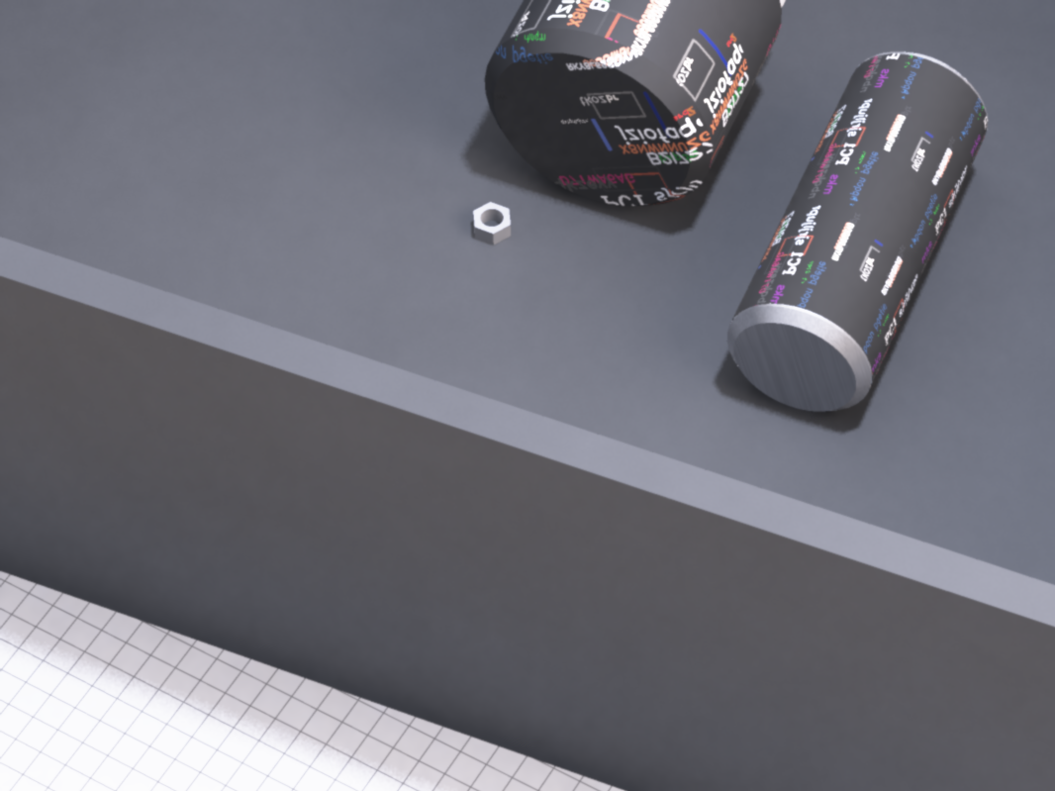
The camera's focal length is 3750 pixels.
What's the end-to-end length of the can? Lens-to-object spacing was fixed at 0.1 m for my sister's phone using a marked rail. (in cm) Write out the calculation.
Distance from the camera ~ 132.2 cm
Endpoints: (777, 401), (943, 63)
Span in the image = sqrt((943 - 777)**2 + (401 - 63)**2) = 377 px
Physical span = distance from the camera * span in the image / focal length = 132.2 * 377 / 3750 = 13.3 cm
